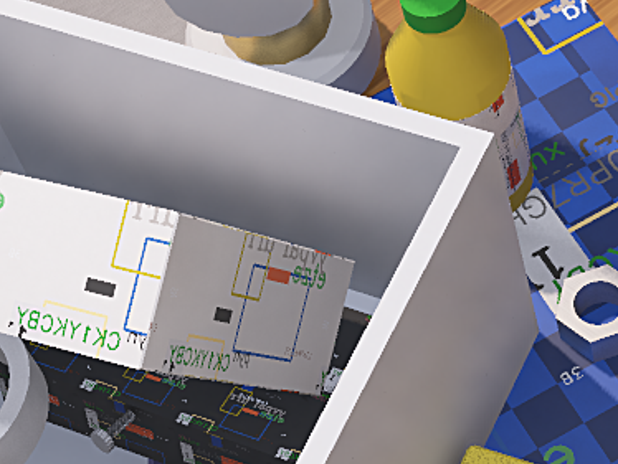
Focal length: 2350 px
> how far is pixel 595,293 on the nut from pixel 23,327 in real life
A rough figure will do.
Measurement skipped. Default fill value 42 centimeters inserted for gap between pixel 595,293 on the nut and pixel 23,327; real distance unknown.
Looks like 32 centimeters.
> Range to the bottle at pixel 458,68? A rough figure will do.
Maybe 110 centimeters.
